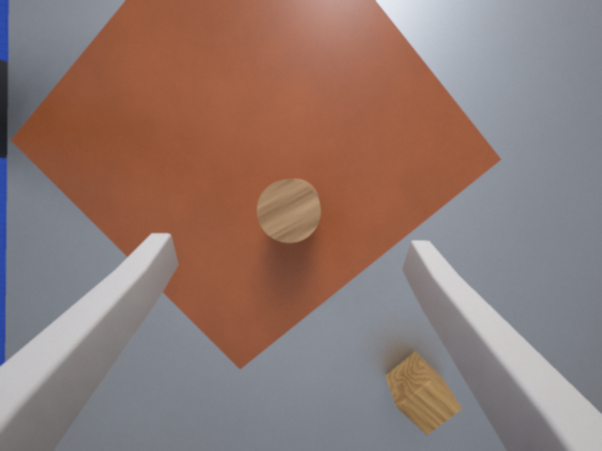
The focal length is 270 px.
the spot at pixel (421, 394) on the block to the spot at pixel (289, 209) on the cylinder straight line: 170 mm.
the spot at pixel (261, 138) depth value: 210 mm.
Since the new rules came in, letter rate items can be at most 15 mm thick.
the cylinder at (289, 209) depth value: 164 mm.
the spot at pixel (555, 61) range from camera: 190 mm.
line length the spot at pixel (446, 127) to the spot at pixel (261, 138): 138 mm.
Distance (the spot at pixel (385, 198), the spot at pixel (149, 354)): 250 mm.
